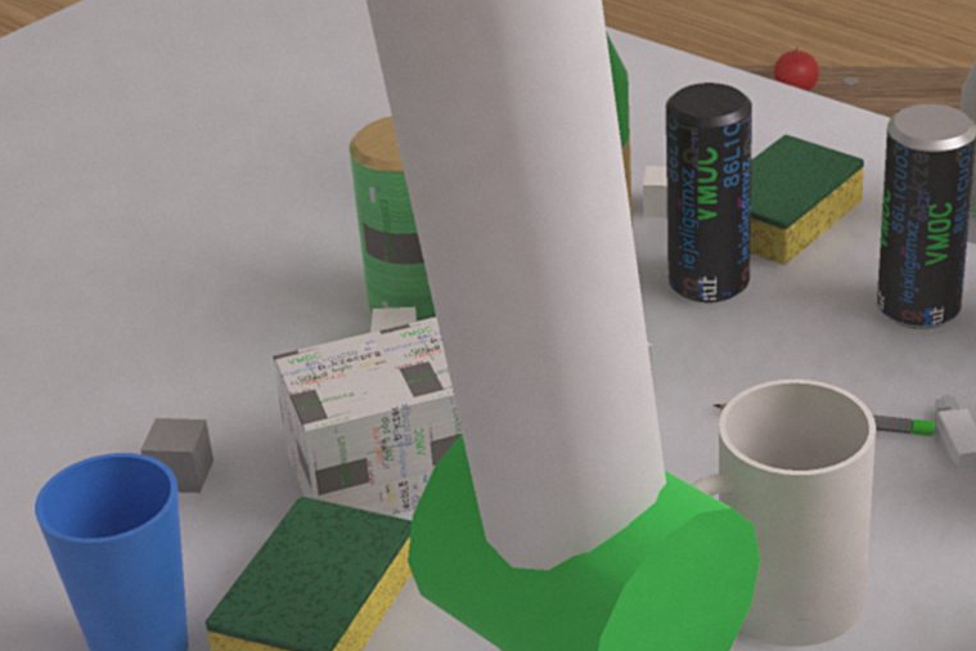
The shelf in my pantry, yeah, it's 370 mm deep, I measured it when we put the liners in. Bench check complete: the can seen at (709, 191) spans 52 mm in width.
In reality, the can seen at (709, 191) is 52 mm wide.
